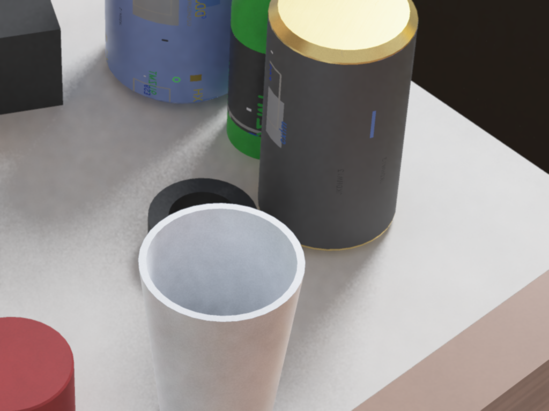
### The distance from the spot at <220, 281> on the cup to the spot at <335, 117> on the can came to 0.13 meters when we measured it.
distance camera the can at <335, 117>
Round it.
Around 1.29 meters.

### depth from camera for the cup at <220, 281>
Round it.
Around 1.24 meters.

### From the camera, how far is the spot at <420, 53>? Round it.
Around 2.09 meters.

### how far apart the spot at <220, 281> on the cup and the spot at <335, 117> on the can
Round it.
0.13 meters.

